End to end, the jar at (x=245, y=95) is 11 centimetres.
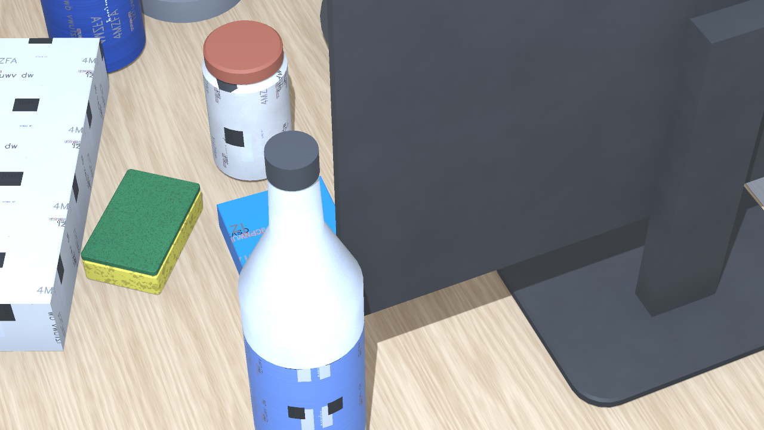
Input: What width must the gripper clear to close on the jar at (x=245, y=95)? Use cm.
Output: 5.4
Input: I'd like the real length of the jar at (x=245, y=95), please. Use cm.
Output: 11
